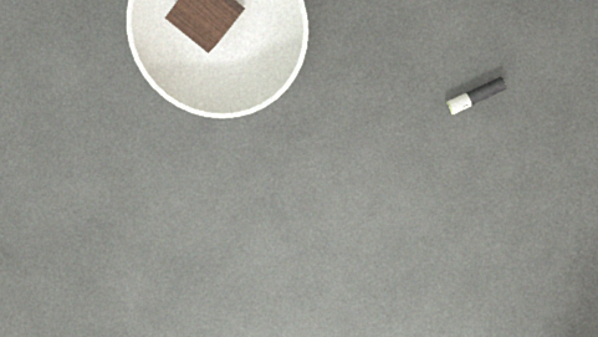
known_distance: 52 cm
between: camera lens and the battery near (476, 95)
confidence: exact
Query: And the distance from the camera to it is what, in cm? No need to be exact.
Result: It's 52 cm away.
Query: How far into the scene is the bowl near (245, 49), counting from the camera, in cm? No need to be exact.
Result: The depth is 51 cm.
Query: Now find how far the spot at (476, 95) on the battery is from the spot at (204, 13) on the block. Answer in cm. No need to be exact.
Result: It comes to 28 cm.
